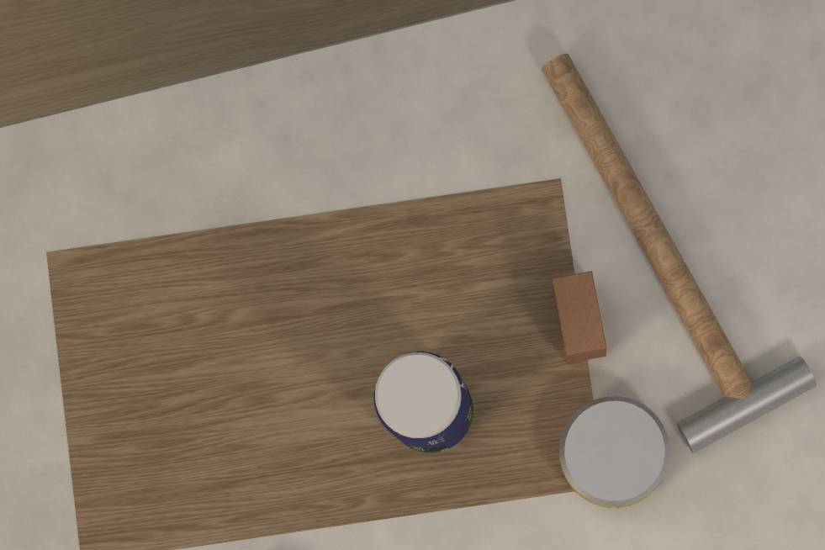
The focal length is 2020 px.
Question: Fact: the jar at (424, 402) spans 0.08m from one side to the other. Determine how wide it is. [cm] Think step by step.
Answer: True size = 8.0 cm (from the question)
So the width is 8.0 cm.
